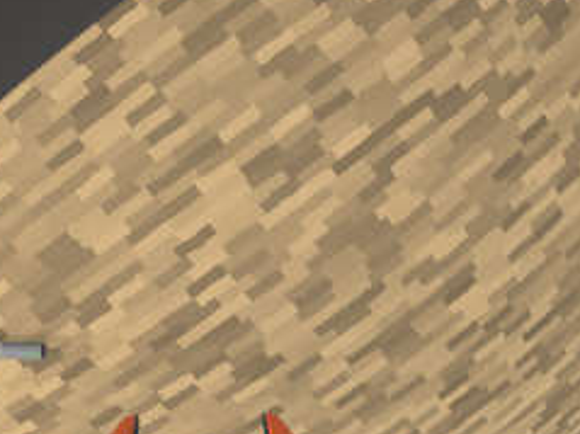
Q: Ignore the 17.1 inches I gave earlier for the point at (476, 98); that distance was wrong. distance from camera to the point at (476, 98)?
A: 16.4 inches
